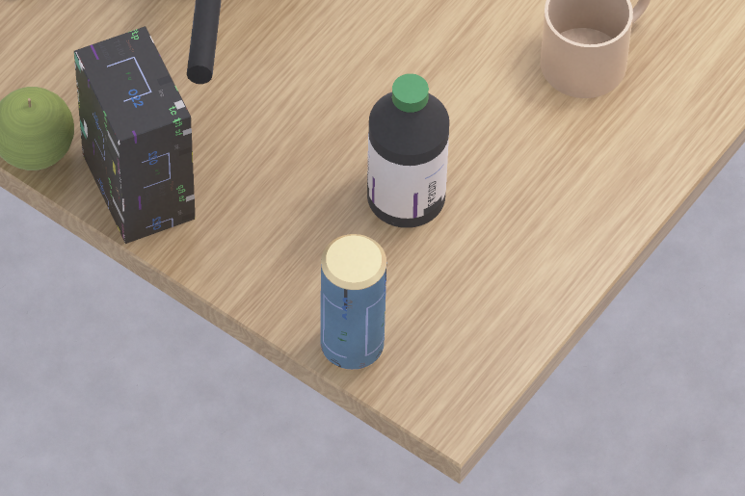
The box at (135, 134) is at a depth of 315 cm.
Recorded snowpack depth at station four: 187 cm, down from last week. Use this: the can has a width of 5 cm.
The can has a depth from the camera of 301 cm.
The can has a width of 5 cm.
